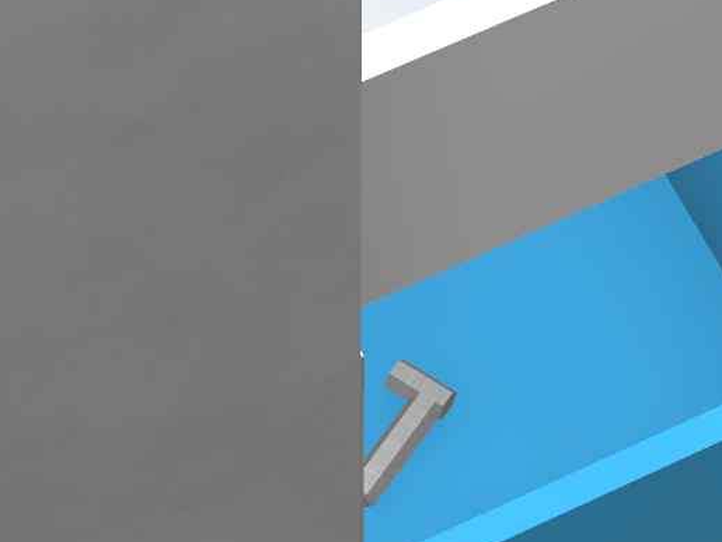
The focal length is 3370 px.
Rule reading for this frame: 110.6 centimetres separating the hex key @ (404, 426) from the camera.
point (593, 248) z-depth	114.7 centimetres
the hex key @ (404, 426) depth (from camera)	110.6 centimetres
